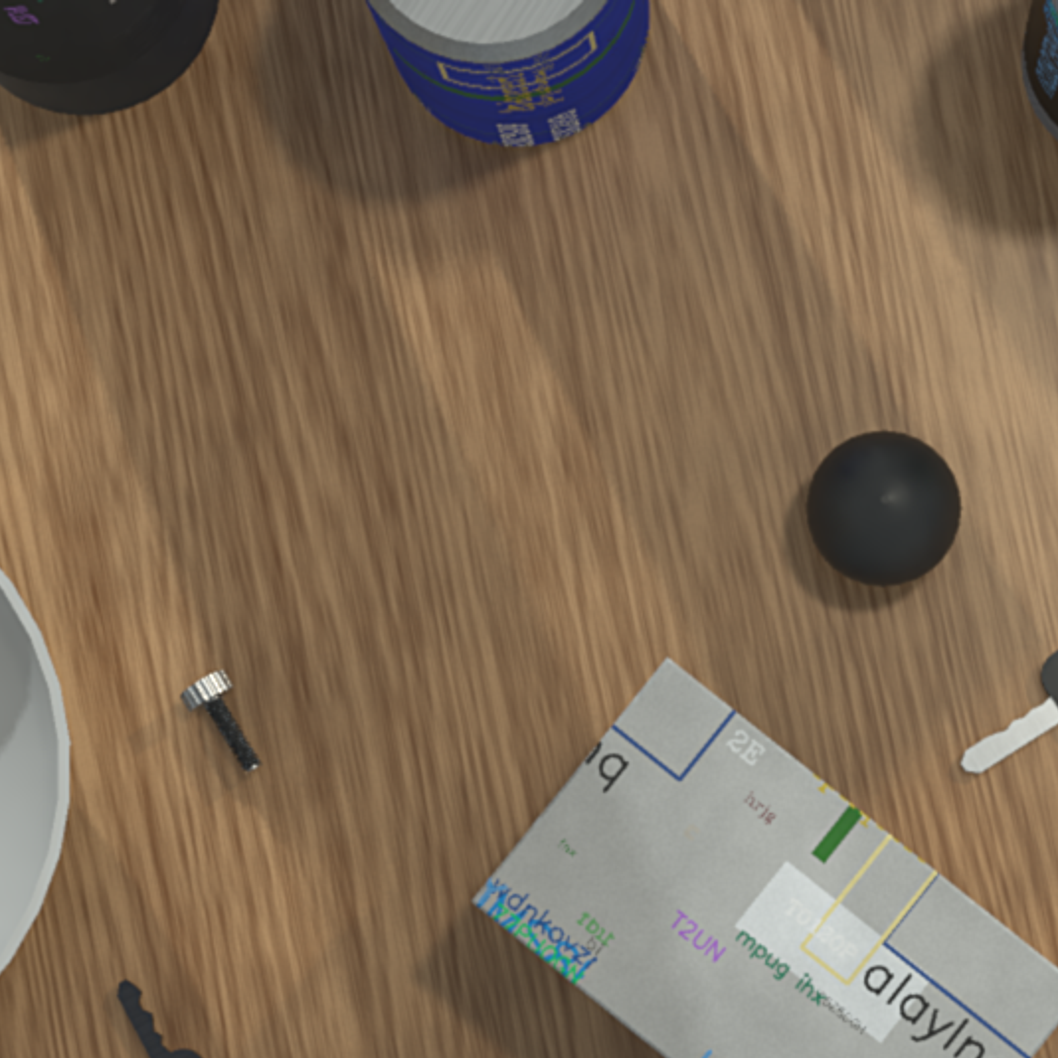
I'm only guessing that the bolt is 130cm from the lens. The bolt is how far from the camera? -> I'd say 105.3cm.
